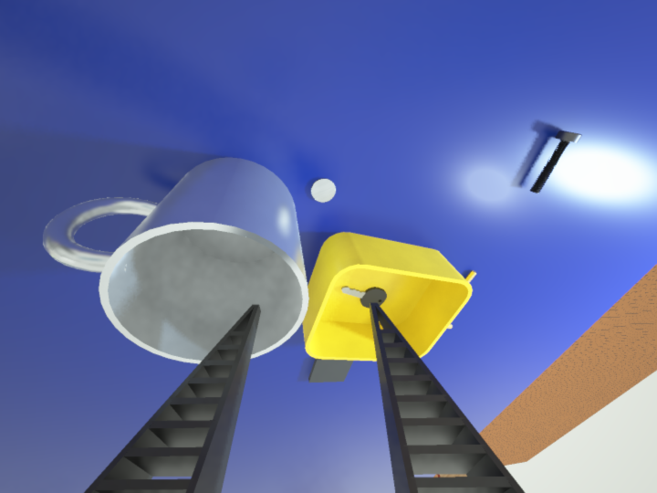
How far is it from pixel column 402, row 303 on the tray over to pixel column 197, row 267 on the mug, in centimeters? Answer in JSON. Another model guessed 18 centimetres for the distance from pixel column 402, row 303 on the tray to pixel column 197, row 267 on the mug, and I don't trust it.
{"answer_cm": 20.8}

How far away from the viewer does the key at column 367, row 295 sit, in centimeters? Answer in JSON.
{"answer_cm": 26.2}

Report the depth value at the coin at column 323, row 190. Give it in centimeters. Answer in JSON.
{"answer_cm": 19.8}

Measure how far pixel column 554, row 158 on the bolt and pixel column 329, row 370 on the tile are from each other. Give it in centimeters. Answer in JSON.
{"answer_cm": 31.4}

